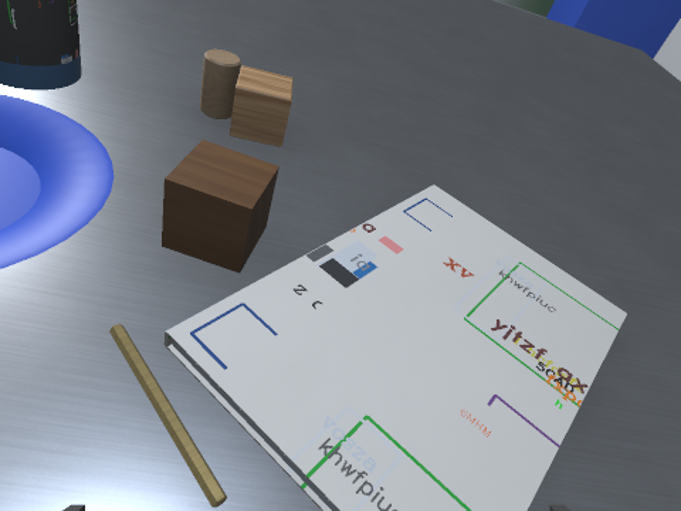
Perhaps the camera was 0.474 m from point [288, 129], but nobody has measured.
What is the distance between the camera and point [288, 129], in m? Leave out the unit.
0.352

